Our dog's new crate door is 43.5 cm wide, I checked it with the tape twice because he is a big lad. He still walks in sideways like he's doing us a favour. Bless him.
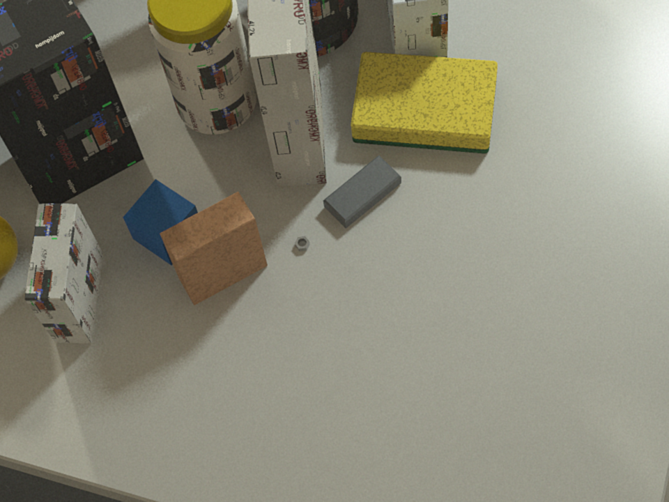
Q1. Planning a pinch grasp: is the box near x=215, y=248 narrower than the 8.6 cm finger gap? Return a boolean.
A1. True

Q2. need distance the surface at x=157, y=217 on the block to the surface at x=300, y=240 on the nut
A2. About 10.9 cm

